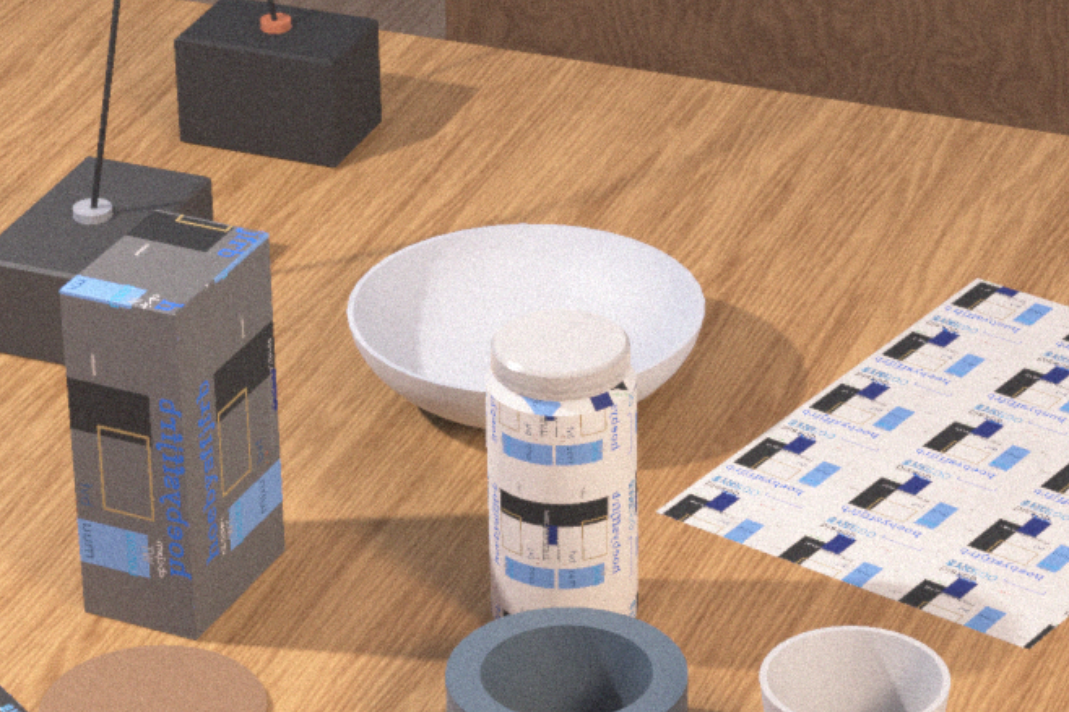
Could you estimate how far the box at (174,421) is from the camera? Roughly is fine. Roughly 1.9 meters from the viewpoint.
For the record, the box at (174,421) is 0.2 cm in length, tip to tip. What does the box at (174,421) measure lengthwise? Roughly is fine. It looks closer to 0.2 meters, so I'd double-check that 0.2 cm.
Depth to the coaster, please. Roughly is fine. Estimated at 1.9 meters.
